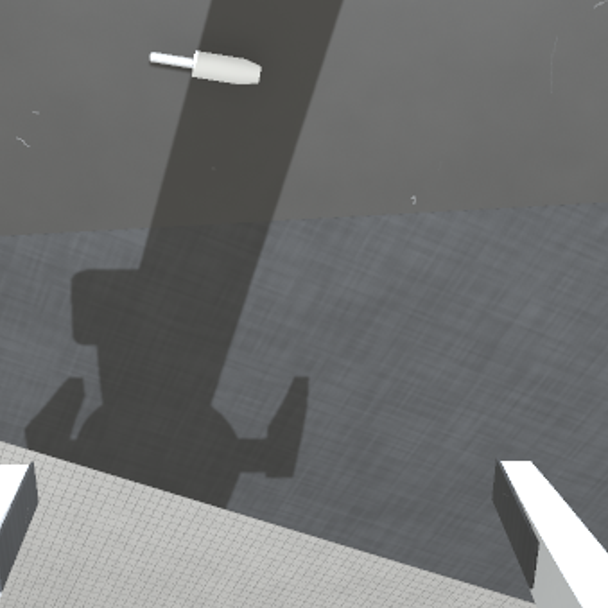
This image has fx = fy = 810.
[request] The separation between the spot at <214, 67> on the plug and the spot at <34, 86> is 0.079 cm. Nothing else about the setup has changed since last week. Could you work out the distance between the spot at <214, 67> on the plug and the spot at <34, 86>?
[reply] I think there's been a mix-up: it looks like 0.079 m, not 0.079 cm.
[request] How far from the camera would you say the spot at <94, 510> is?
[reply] 1.647 m
